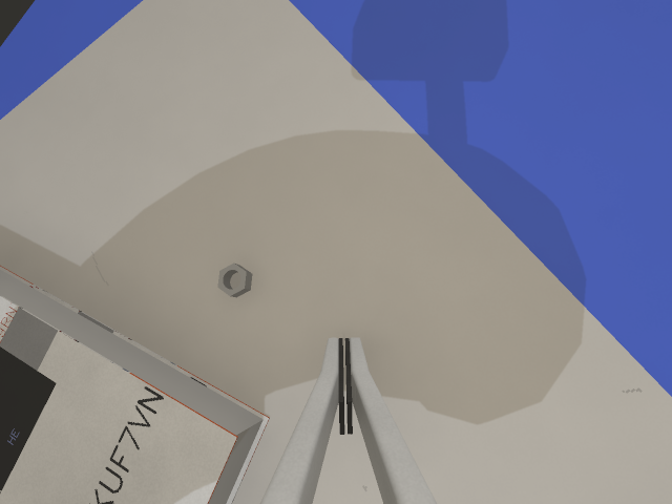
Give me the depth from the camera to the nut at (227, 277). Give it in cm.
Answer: Approx. 17.2 centimetres
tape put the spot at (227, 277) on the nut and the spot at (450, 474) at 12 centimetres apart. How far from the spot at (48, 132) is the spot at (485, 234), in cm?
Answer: Approx. 24 centimetres
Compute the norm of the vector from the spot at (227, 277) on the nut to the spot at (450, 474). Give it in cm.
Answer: 12 centimetres
